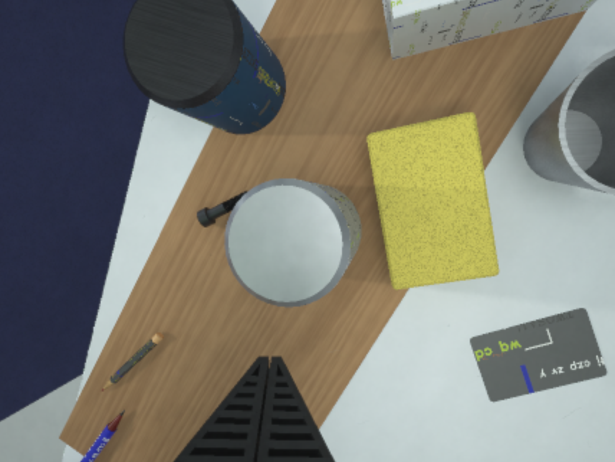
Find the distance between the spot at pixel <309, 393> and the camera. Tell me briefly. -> Seen from the camera, the spot at pixel <309, 393> lies at a depth of 35.8cm.
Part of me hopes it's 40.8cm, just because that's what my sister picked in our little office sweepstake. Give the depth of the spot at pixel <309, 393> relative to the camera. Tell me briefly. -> The range from the camera to the spot at pixel <309, 393> is 35.8cm.
